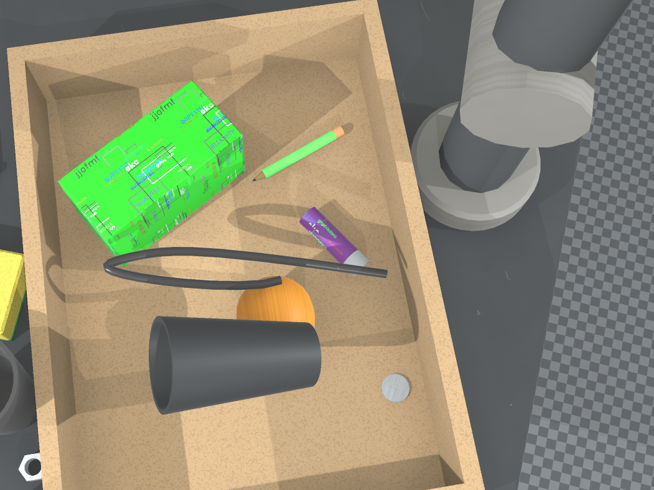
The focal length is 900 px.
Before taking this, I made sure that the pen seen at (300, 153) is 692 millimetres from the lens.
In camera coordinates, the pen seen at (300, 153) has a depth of 692 millimetres.
